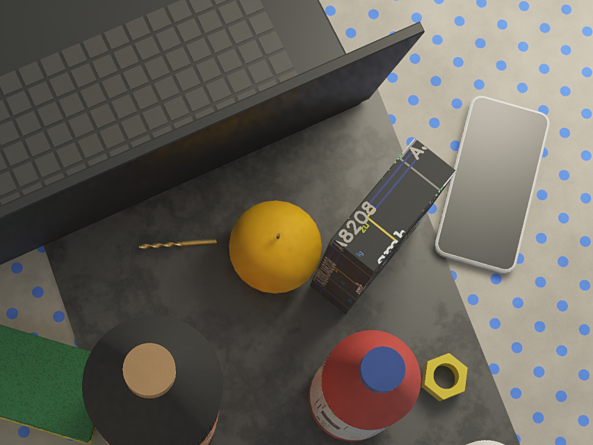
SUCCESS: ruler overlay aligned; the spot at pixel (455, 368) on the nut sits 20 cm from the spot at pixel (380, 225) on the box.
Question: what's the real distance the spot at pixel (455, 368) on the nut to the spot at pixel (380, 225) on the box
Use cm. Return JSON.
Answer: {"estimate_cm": 20}

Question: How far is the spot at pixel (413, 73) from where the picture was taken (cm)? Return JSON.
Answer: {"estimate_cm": 118.9}

